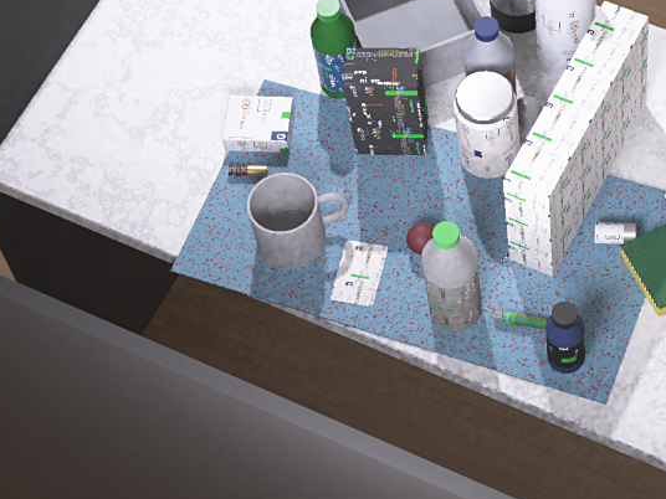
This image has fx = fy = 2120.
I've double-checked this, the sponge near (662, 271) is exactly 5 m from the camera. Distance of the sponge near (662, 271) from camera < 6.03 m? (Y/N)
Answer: Y.
